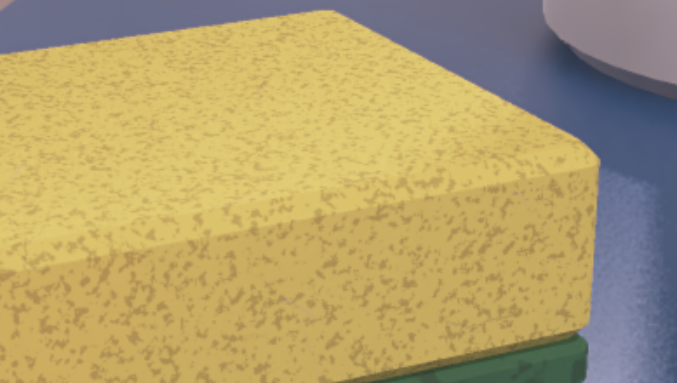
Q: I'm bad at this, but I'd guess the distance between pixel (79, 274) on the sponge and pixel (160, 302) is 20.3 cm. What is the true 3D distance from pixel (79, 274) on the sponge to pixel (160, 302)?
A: 1 cm
